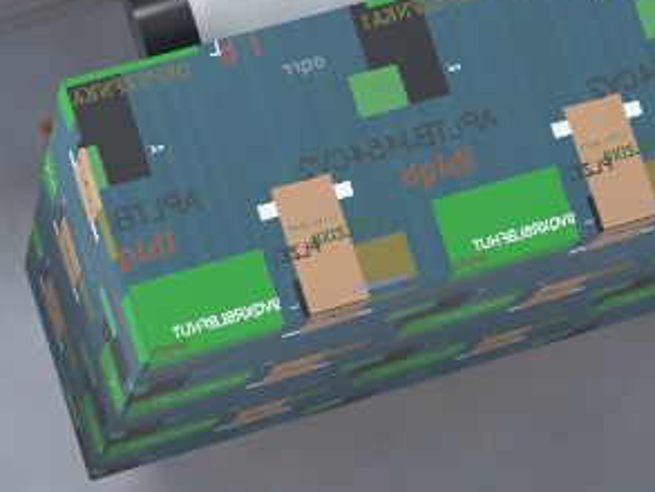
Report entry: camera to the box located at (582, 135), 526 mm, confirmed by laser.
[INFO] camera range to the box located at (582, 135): 526 mm
